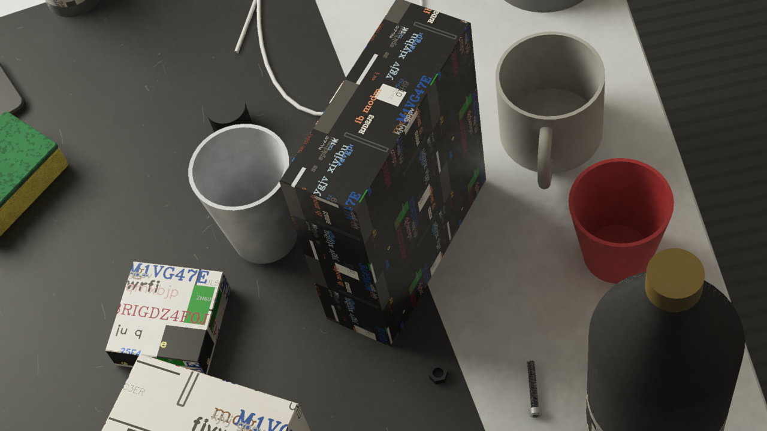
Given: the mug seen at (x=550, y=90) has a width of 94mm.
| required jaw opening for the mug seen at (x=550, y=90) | 94mm. |
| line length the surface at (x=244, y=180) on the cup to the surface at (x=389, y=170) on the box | 253mm. |
